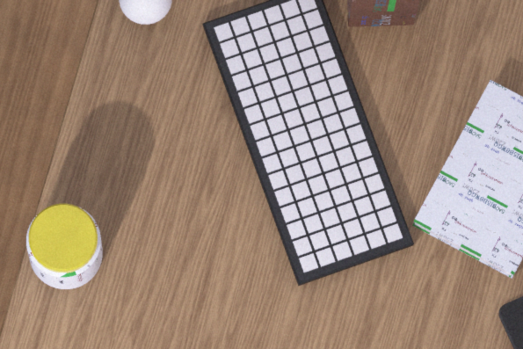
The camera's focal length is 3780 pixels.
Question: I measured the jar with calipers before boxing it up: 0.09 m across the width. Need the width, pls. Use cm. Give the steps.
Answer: True span = 9.0 cm, as given
No estimate is needed, so the answer is 9.0 cm.
